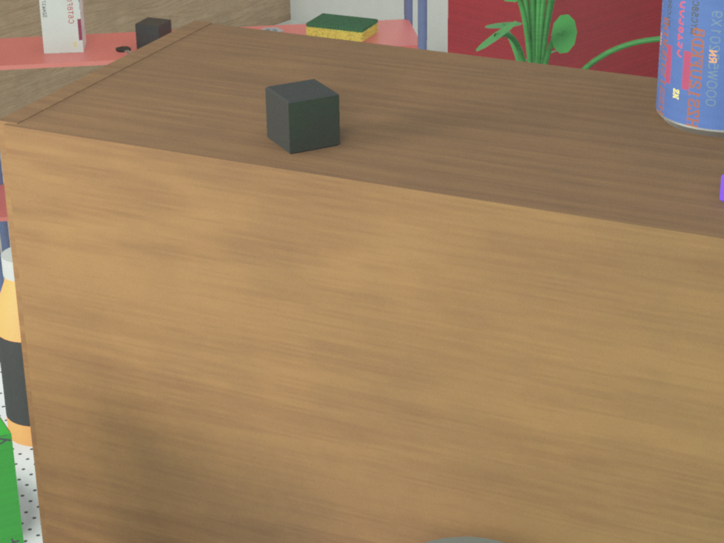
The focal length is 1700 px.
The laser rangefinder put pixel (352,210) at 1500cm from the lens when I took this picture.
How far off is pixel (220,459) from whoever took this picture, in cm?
87.5cm

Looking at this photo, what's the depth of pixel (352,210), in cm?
1500cm can't be right. It looks like about 78.2cm.

